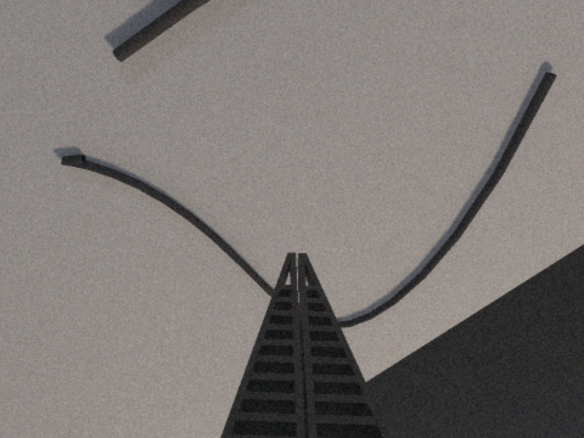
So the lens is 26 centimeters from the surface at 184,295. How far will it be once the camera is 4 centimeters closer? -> 22 centimeters
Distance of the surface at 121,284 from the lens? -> 25.2 centimeters
